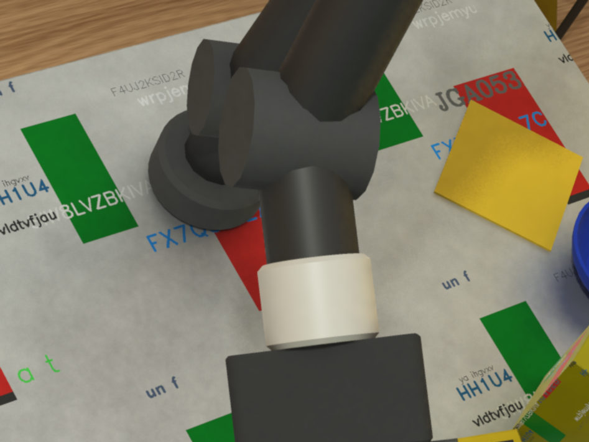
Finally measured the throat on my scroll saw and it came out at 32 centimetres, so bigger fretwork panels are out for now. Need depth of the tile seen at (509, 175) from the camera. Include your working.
Physical span: about 9.9 cm
Edges: (452, 146), (566, 204)
Apparent span = sqrt((566 - 452)^2 + (204 - 146)^2) = 128 px
Focal length: about 2140 px
Depth = focal length * physical span / apparent span = 2140 * 9.9 / 128 = 165.5 cm
